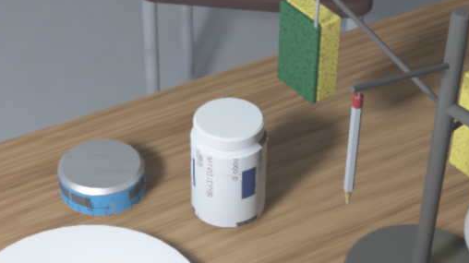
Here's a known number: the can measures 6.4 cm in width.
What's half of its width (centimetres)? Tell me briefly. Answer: That comes to 3.2 cm.
